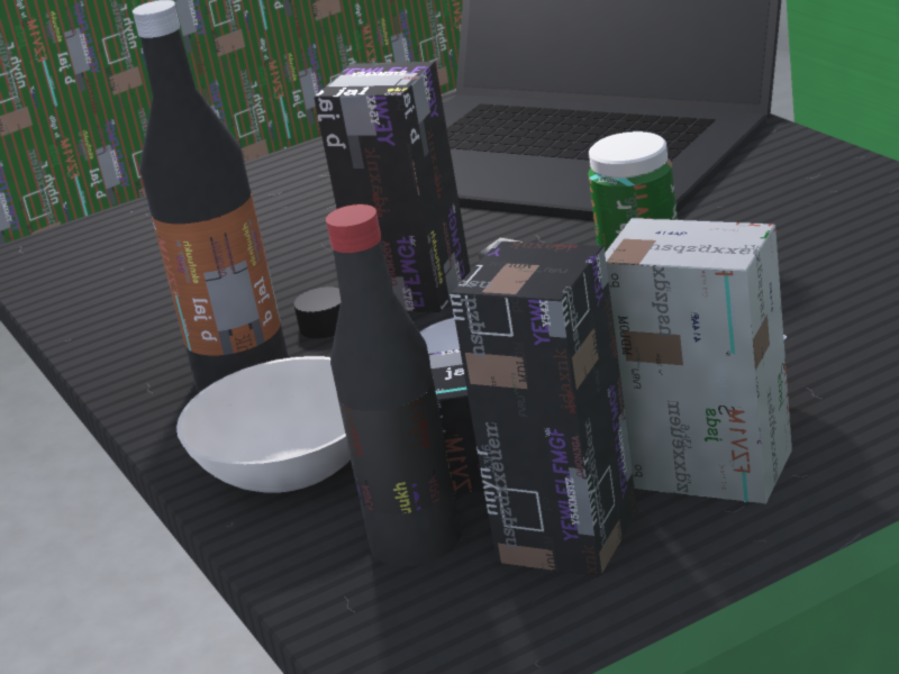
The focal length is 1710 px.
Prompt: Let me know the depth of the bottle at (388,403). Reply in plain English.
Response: The camera is separated from the bottle at (388,403) by 40.5 in.

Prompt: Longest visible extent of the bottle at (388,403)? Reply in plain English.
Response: The span of the bottle at (388,403) along its longest direction is 9.3 in.

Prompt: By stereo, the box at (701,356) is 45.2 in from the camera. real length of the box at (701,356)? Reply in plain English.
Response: The overall length of the box at (701,356) works out to 7.6 in.

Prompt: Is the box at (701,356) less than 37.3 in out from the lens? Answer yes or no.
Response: No

